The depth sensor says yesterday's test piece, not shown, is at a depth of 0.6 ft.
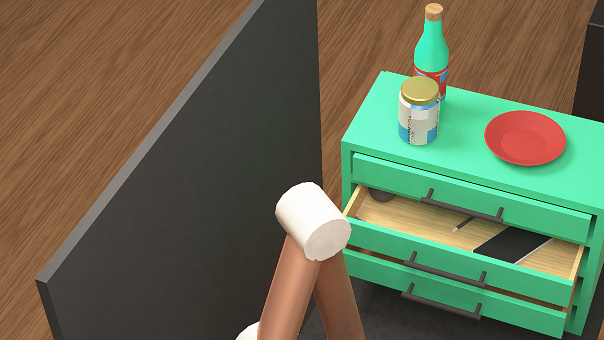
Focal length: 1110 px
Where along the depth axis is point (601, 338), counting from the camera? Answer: The camera is separated from point (601, 338) by 10.7 ft.
